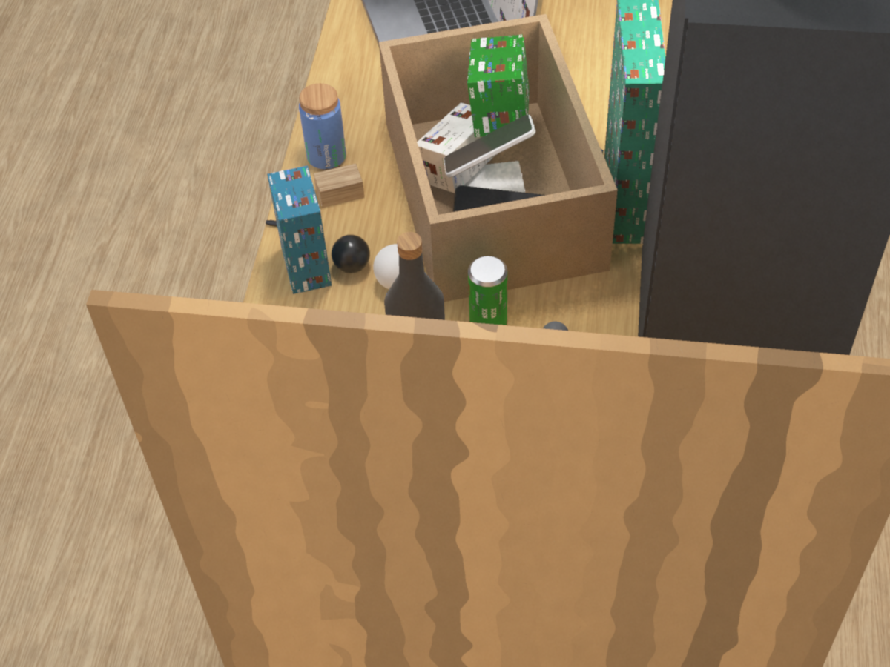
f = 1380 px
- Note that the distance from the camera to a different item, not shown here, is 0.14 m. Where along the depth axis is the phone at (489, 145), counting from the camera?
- About 1.96 m
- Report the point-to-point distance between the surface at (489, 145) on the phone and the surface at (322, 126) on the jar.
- About 0.28 m
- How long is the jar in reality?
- About 0.14 m
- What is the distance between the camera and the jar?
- About 2.07 m
